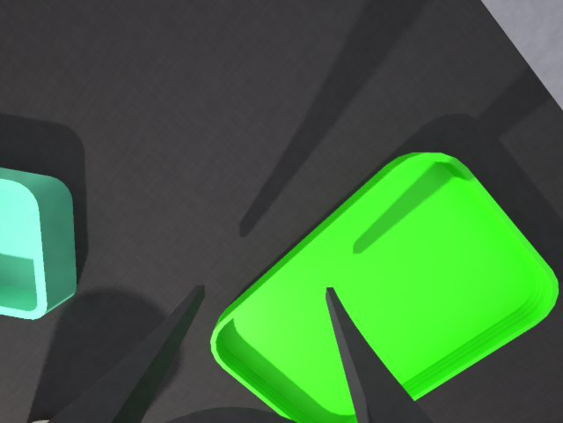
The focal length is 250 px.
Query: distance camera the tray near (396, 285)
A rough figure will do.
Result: It's 16 cm away.
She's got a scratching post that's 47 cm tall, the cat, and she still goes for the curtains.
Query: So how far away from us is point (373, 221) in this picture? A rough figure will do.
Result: Roughly 15 cm from the viewpoint.
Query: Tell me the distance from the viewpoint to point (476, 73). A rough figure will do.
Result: Approximately 13 cm.
